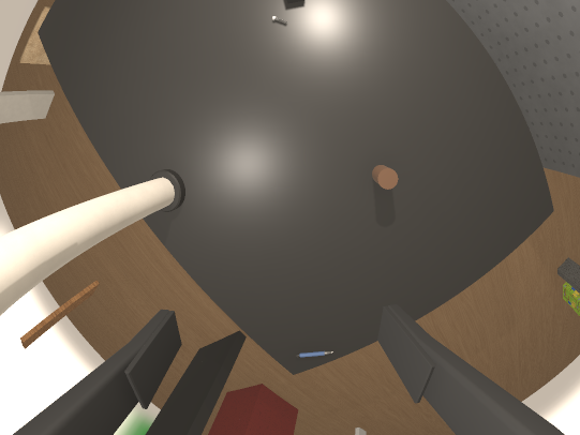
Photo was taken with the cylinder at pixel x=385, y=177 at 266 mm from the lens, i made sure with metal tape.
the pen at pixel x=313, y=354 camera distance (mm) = 409
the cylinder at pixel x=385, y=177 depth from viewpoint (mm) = 266
